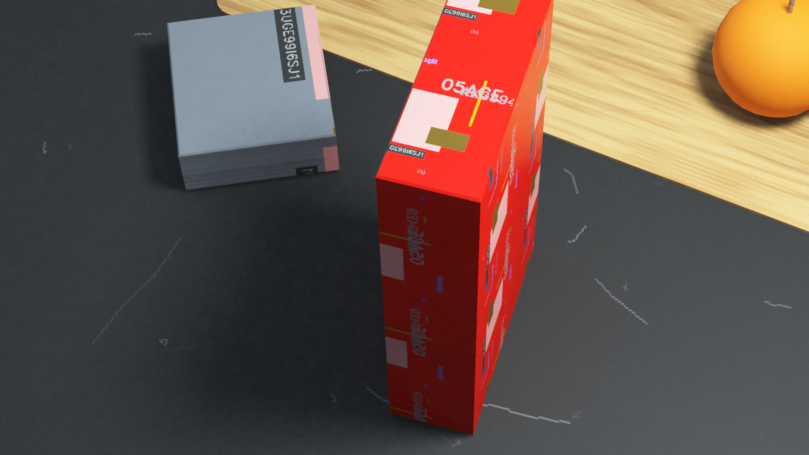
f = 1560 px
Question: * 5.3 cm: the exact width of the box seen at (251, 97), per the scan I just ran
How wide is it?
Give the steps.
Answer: True span = 5.3 cm, as given
No estimate is needed, so the answer is 5.3 cm.
